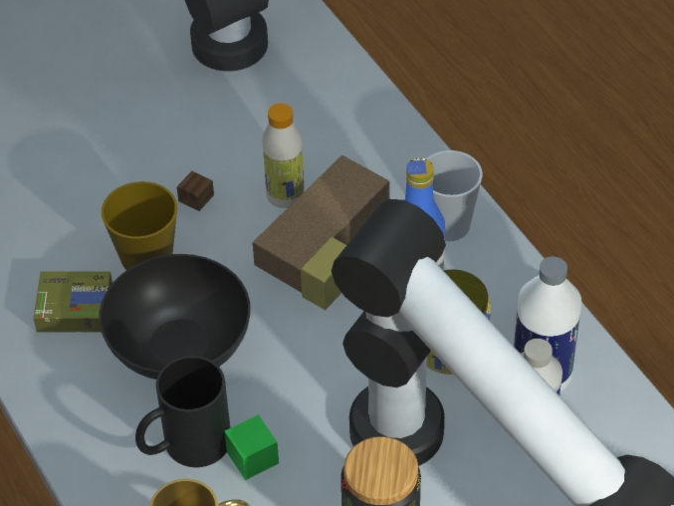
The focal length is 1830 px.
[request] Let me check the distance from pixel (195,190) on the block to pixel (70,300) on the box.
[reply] approximately 0.7 feet
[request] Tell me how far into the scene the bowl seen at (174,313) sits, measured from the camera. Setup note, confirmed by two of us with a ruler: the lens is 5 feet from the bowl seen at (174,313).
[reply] 5 feet
